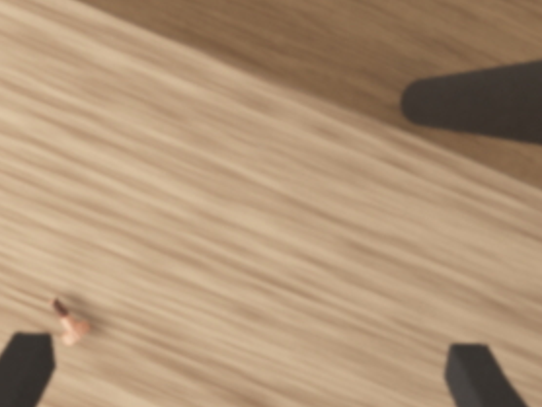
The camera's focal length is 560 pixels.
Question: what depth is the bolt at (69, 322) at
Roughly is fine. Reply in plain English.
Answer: Looks like 30 centimeters.

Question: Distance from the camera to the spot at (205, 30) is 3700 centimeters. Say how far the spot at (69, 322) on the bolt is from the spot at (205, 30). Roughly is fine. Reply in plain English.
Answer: Estimated: 83 centimeters.

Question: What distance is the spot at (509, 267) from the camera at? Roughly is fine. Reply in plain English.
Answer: Somewhere near 30 centimeters.

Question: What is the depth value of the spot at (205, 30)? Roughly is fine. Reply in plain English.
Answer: About 103 centimeters, going by the photo. Is 3700 centimeters a typo?

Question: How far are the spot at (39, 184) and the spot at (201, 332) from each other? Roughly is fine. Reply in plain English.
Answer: About 12 centimeters, straight-line.

